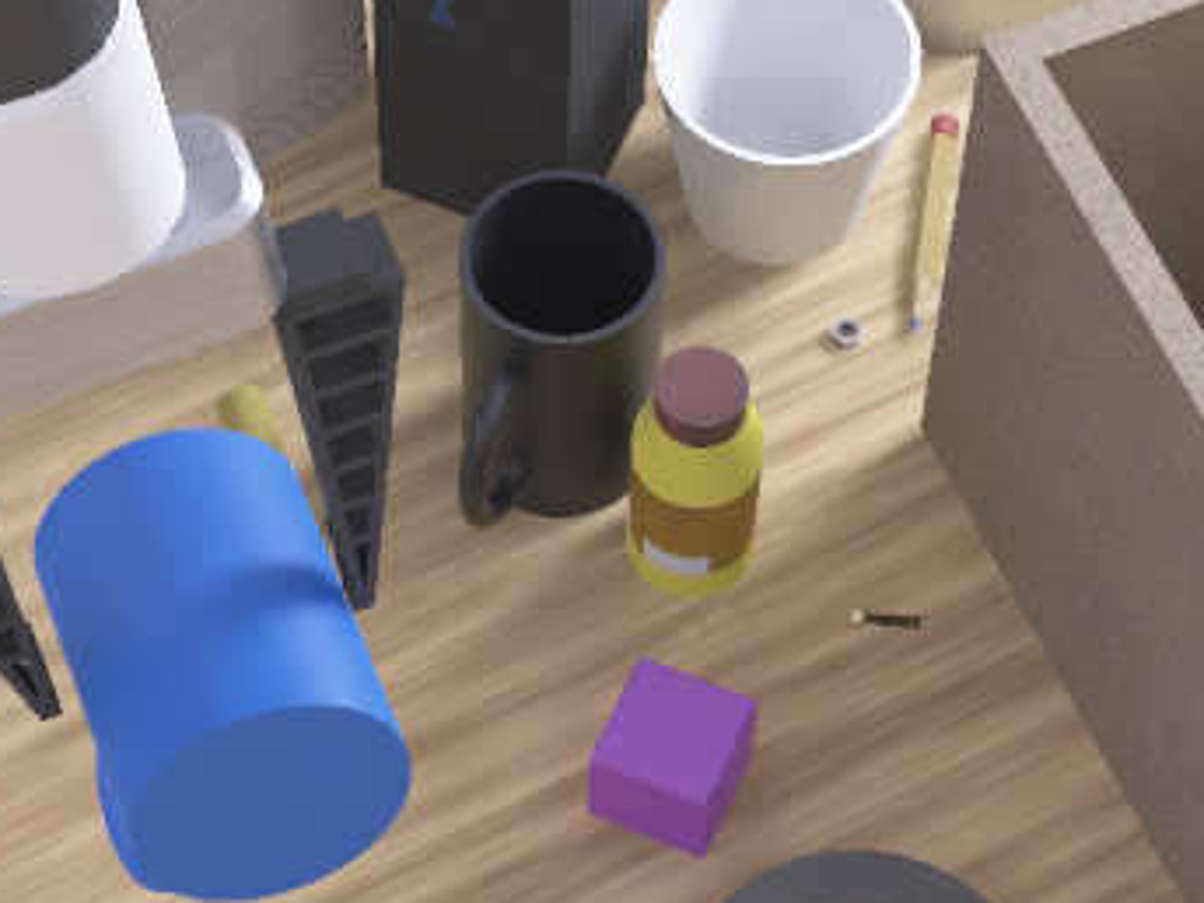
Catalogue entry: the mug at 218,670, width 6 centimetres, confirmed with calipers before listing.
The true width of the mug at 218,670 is 6 centimetres.
